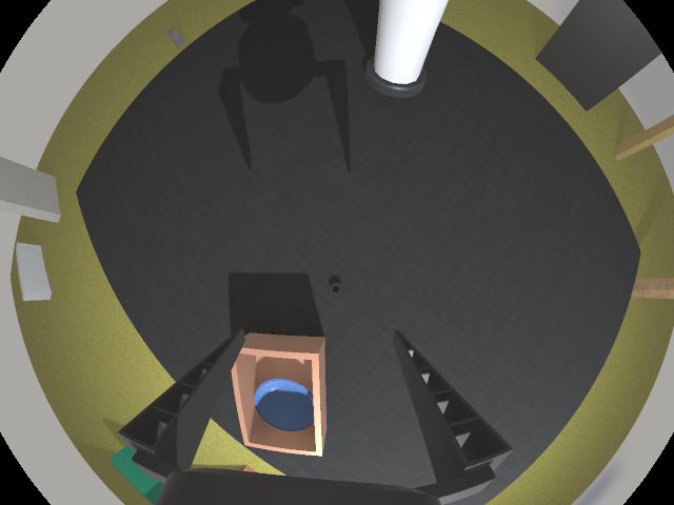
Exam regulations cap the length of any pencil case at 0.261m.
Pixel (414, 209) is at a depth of 0.268m.
